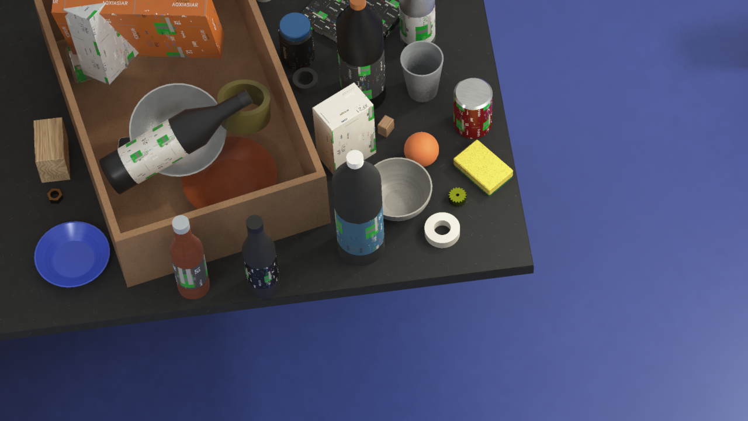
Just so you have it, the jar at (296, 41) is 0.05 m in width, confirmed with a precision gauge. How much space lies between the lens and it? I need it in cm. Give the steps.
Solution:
Physical span = 5.0 cm (your figure)
Edges: (279, 43), (313, 39)
Apparent span = √((313 − 279)² + (43 − 39)²) = 34 px
Focal length ≈ 2170 px
Depth = focal length × physical span ÷ apparent span = 2170 × 5.0 ÷ 34 = 319.1 cm
